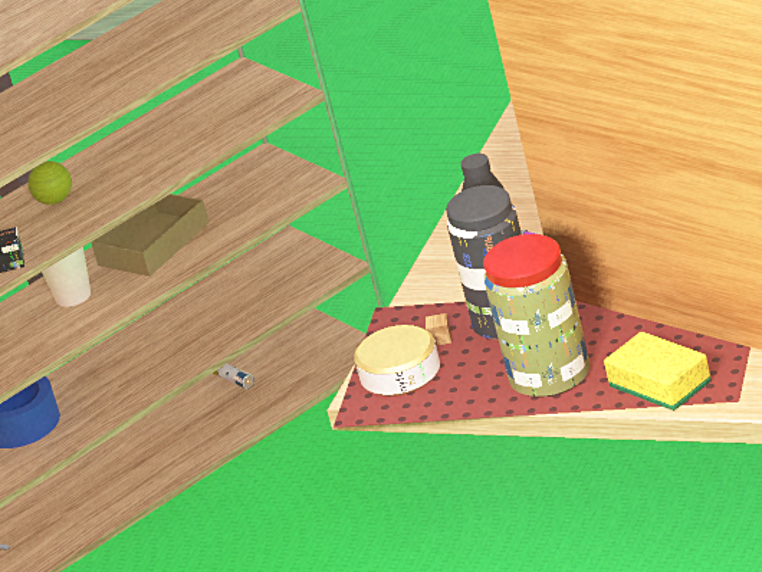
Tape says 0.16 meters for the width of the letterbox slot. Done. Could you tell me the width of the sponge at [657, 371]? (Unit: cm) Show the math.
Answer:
Depth ≈ 388.8 cm
Edge pixels: (646, 400), (668, 342)
Size in the image = √((668 − 646)² + (400 − 342)²) = 62 px
Focal length ≈ 3870 px
Physical size = depth × size in the image / focal length = 388.8 × 62 / 3870 = 6.2 cm
